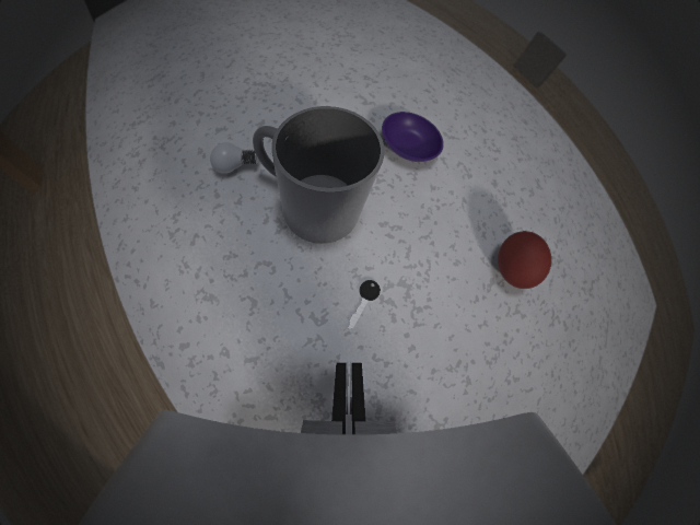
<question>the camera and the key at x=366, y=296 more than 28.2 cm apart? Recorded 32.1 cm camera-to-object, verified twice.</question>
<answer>Yep.</answer>
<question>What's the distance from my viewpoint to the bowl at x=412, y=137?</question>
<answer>39.6 cm.</answer>
